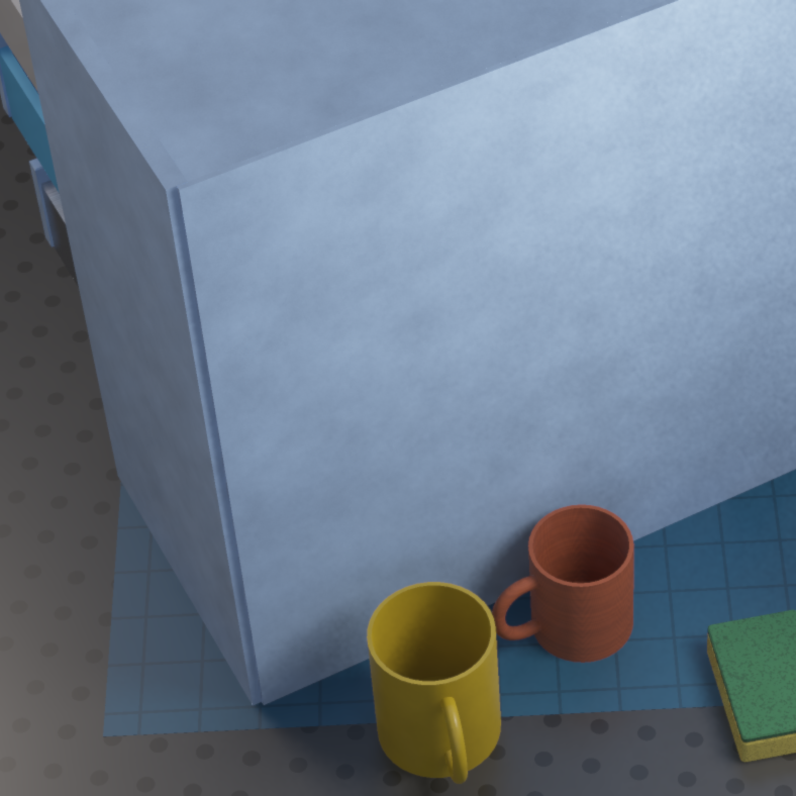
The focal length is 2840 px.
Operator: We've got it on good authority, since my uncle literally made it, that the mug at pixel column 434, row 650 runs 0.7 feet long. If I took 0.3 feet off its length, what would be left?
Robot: 0.4 feet
